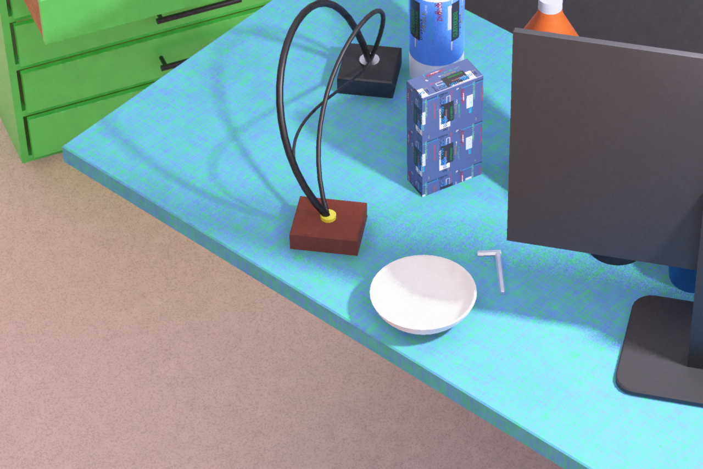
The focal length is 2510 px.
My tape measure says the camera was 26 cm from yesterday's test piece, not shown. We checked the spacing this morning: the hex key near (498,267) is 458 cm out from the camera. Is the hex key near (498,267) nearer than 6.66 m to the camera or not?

Yes

